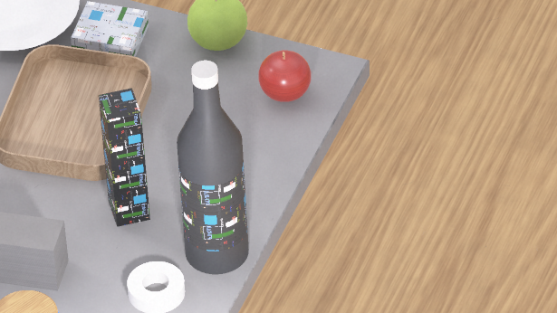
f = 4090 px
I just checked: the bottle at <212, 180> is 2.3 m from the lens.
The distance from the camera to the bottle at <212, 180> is 2.3 m.
